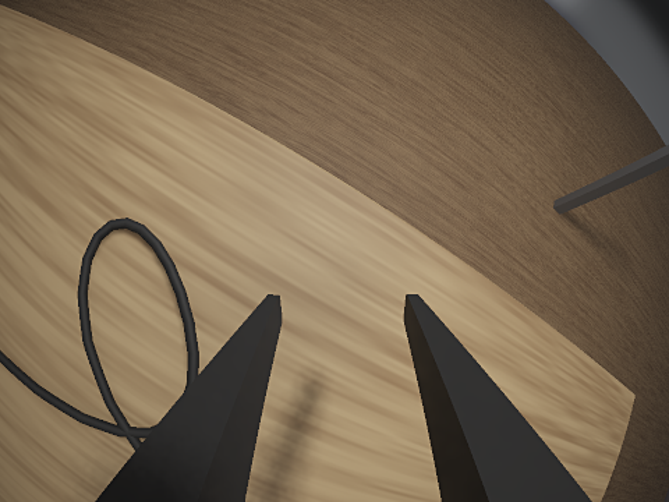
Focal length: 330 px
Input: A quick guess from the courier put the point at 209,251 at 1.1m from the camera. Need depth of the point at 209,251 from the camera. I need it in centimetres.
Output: 14.2
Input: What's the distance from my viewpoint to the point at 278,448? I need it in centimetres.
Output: 12.9
